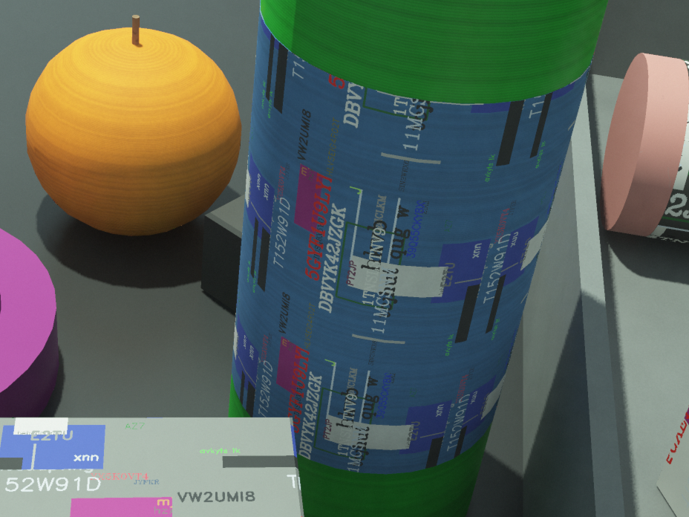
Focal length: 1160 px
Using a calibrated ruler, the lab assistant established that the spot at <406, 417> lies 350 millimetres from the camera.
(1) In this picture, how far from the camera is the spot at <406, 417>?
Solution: 350 millimetres
